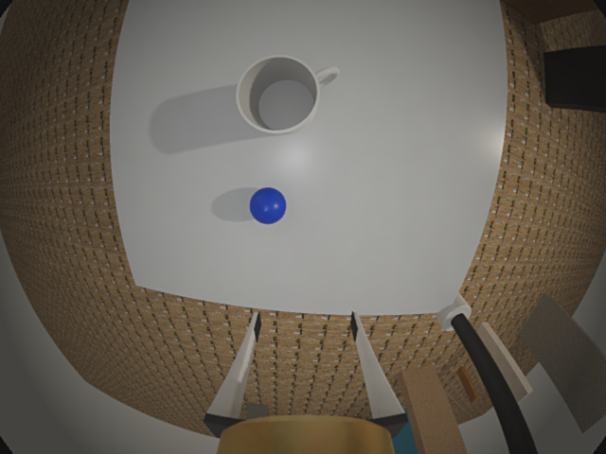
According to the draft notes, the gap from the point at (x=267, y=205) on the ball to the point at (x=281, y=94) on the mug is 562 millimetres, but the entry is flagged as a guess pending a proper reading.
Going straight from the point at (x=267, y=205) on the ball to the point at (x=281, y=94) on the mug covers 171 millimetres.
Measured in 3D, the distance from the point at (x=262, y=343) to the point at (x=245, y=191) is 1345 millimetres.
